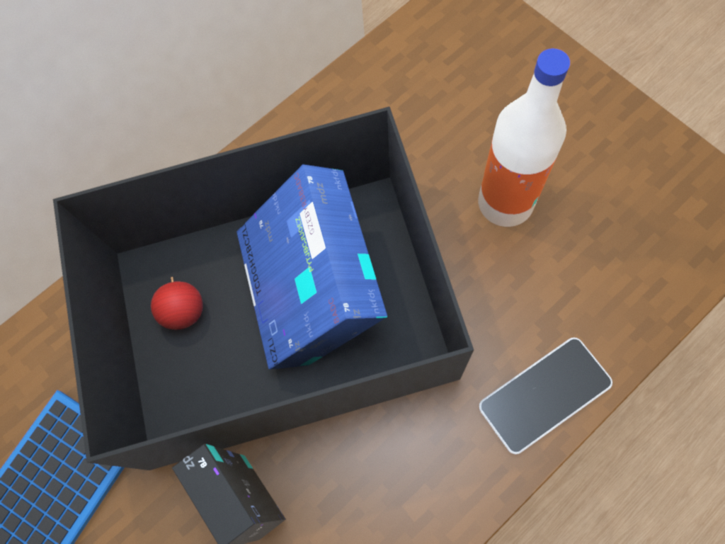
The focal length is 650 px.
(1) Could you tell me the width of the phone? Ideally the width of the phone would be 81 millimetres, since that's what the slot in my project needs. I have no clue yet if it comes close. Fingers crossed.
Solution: 73 millimetres.
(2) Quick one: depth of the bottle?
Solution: 699 millimetres.
